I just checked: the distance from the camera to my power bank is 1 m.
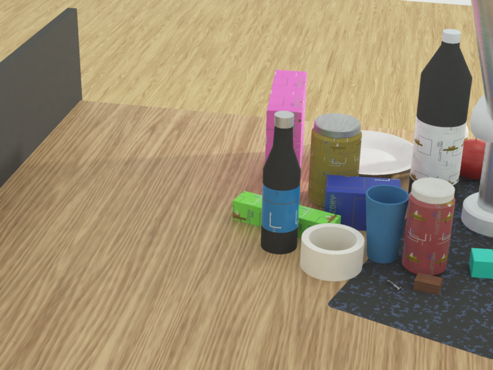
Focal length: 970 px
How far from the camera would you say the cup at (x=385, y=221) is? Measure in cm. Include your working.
Physical size ≈ 12.4 cm
Opposite edges: (387, 185), (387, 263)
Size in the image = 263 − 185 = 78 px
Distance from the camera = focal length × physical size / size in the image = 970 × 12.4 / 78 = 154.2 cm
